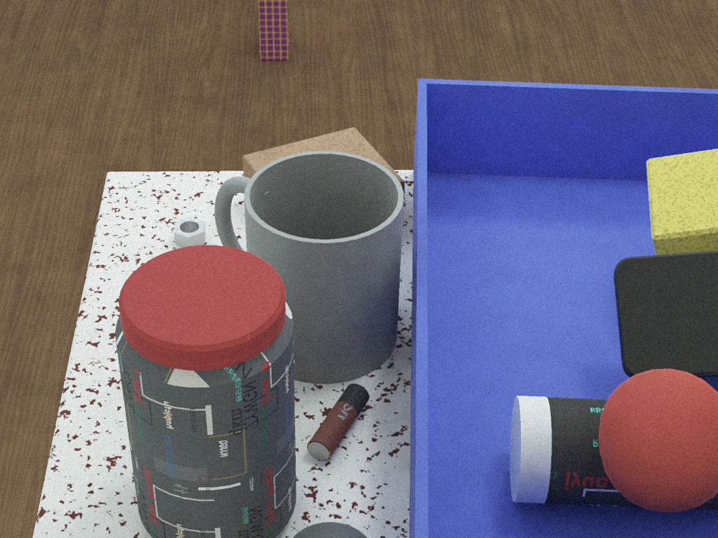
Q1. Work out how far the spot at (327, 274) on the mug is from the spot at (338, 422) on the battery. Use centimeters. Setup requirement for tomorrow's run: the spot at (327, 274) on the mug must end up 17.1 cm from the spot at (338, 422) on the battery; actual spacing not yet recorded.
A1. A string stretched from the spot at (327, 274) on the mug to the spot at (338, 422) on the battery would measure 8.1 cm.

